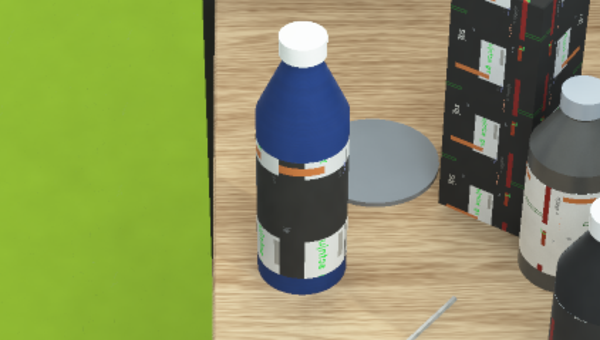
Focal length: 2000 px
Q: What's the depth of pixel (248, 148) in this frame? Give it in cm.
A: about 144 cm
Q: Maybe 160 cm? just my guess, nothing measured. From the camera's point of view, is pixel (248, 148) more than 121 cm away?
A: yes
